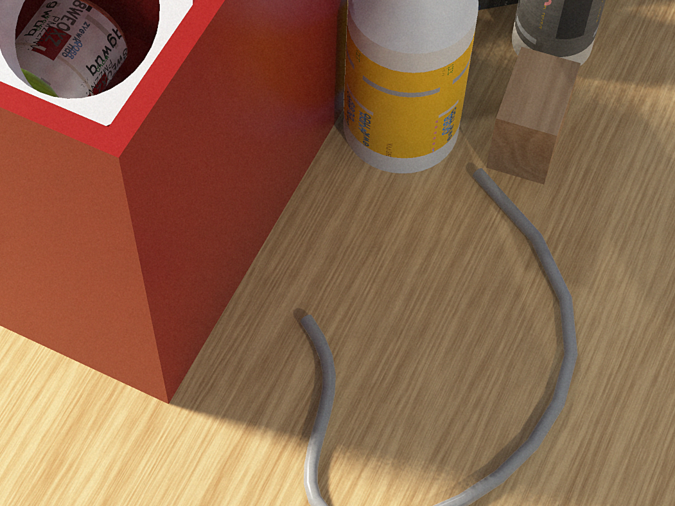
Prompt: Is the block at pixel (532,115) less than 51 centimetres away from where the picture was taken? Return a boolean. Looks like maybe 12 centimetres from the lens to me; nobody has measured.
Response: false

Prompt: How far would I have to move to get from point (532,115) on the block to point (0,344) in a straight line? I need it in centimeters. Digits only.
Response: 30

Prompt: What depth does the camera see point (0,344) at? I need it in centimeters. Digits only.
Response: 73

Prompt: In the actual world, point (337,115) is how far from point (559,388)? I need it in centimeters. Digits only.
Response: 20

